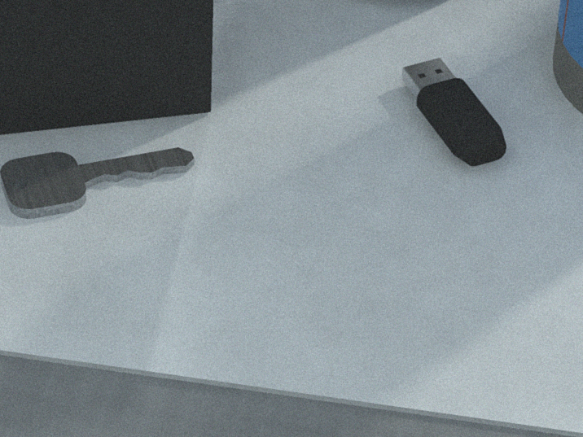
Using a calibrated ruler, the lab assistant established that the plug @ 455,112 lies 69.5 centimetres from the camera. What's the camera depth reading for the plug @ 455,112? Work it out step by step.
Depth: about 69.5 cm (given)
There's nothing to calculate: the depth is 69.5 cm.
